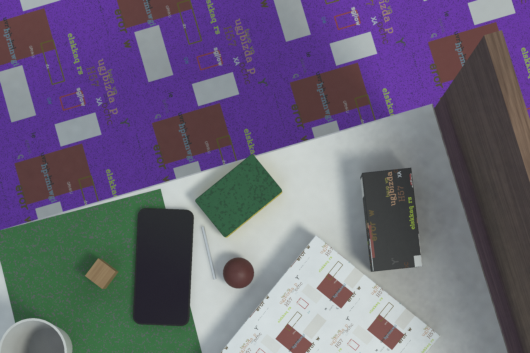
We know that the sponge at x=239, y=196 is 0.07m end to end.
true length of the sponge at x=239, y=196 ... 0.07m
